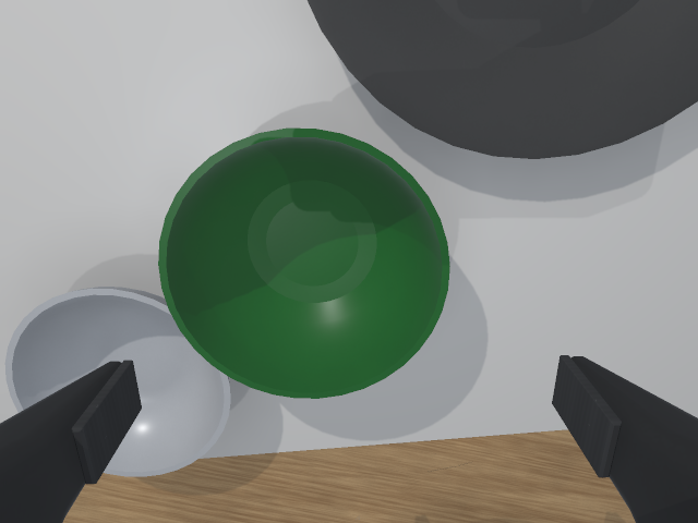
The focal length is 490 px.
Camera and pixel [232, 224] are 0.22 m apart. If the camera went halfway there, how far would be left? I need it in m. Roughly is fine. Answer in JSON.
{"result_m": 0.11}
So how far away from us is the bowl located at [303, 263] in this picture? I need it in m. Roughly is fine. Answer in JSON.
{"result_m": 0.23}
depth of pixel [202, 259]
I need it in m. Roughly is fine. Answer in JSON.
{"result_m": 0.21}
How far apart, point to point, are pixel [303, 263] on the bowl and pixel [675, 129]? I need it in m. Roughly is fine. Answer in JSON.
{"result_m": 0.18}
